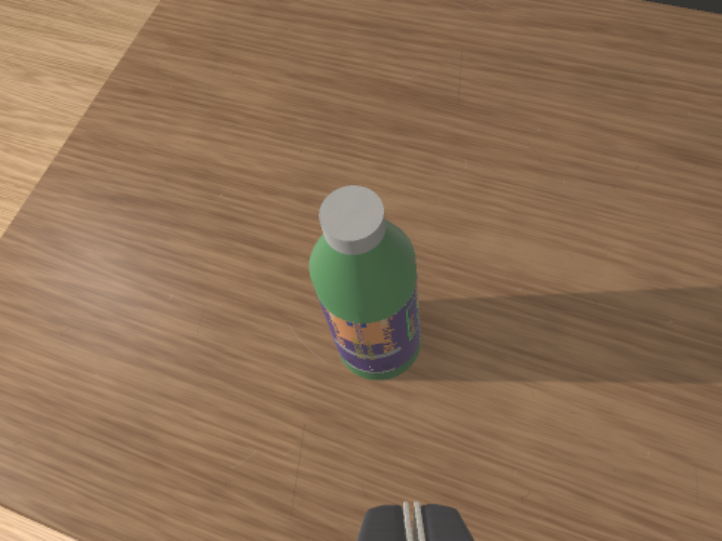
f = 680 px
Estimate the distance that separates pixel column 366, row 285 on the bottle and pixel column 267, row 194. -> 20.8 cm
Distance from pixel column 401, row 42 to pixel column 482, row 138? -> 12.1 cm
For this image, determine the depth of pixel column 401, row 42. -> 57.4 cm
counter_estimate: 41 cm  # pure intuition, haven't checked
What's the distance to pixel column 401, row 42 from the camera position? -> 57.4 cm
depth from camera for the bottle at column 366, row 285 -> 33.3 cm
